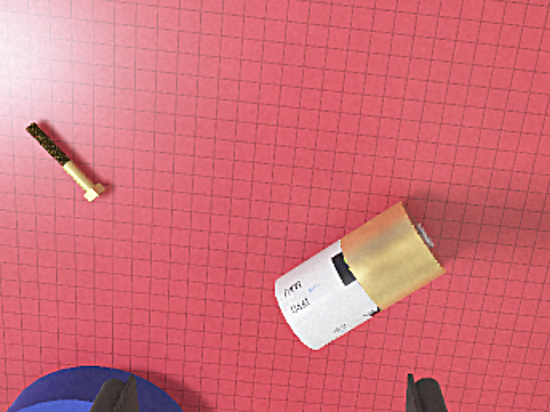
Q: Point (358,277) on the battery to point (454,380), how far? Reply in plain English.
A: Estimated: 9 cm.
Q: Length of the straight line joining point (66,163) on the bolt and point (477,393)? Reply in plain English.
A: My estimate is 20.8 cm.
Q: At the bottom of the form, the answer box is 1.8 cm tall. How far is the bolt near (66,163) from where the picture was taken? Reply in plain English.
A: The camera is 23.7 cm from the bolt near (66,163).
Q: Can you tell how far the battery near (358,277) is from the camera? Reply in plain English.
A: 21.6 cm.
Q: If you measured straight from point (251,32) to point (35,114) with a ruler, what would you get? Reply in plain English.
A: About 9.3 cm apart.
